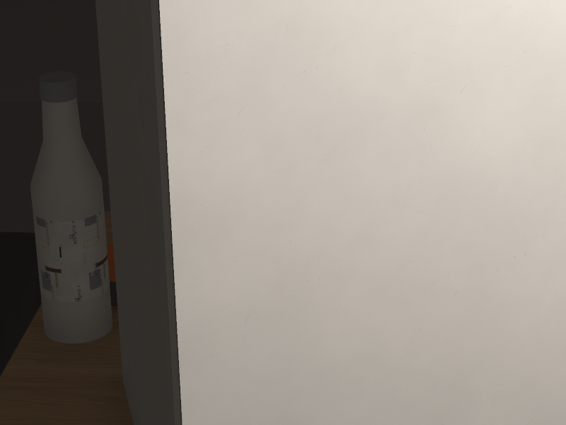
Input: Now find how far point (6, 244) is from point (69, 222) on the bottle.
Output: About 182.8 cm, straight-line.
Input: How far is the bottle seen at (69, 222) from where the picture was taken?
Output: It's 119.2 cm away.
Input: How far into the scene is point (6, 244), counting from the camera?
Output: Close to 297.6 cm.
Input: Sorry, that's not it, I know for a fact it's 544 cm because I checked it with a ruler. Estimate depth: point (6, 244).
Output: From what you told me, 544 cm.
